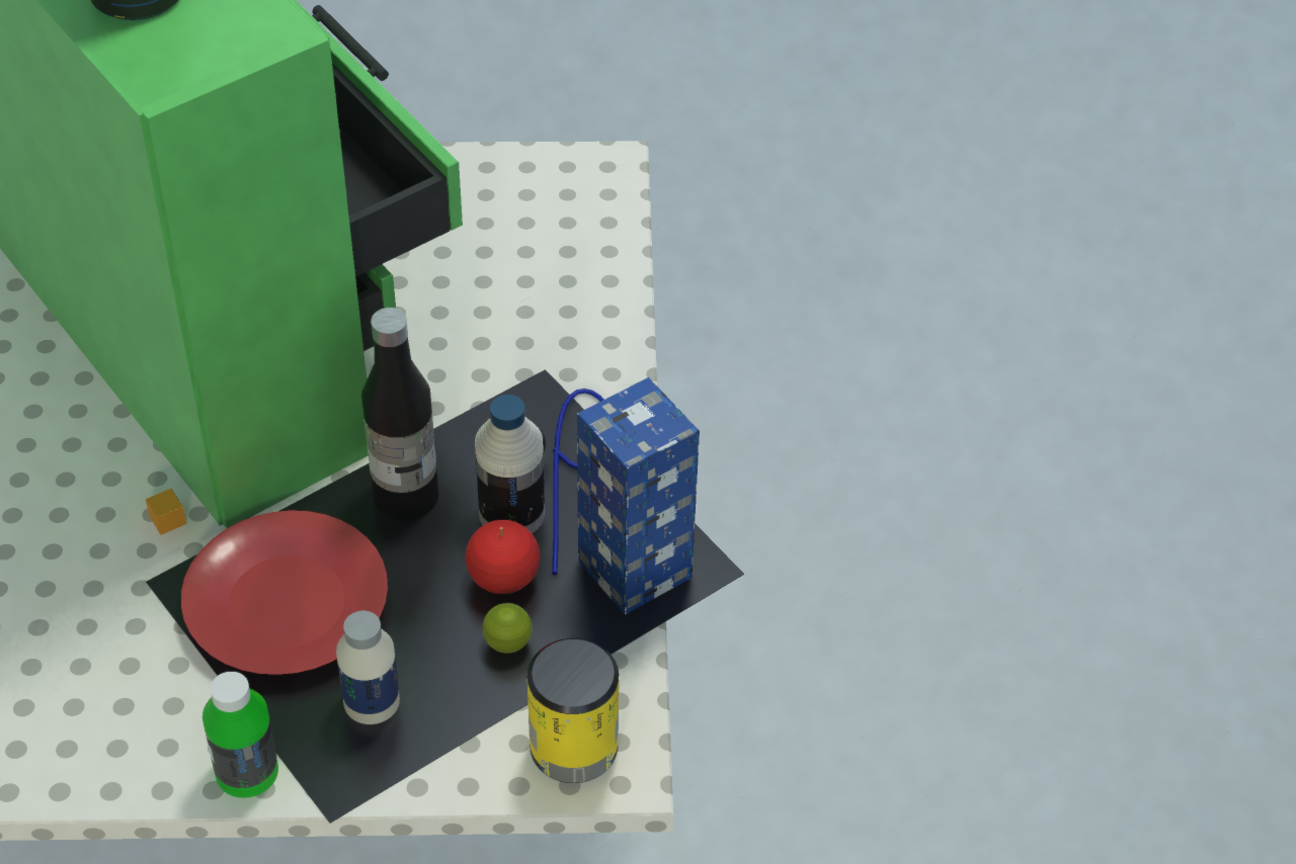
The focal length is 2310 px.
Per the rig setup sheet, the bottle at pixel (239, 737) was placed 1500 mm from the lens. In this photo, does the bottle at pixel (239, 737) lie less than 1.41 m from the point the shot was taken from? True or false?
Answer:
False.
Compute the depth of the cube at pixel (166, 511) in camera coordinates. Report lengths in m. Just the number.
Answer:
1.69
